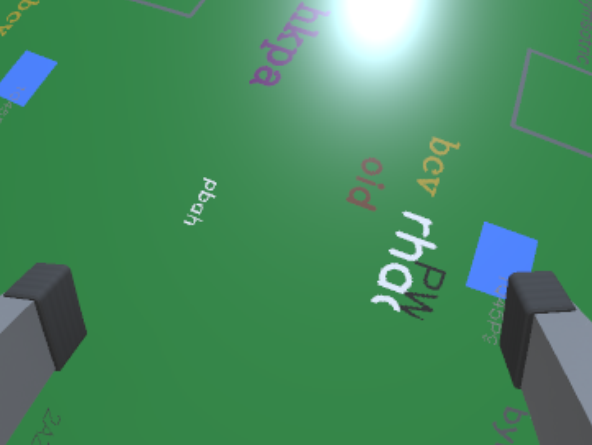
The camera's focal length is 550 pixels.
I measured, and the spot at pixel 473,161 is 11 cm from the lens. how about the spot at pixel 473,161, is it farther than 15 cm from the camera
Nope.

